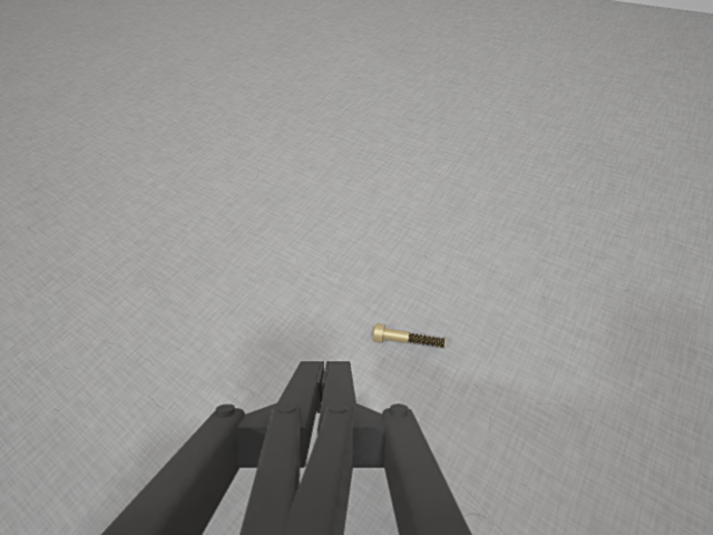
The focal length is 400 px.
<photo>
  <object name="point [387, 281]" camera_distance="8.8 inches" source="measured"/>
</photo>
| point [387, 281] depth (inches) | 8.8 |
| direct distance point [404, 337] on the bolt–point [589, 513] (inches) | 3.8 |
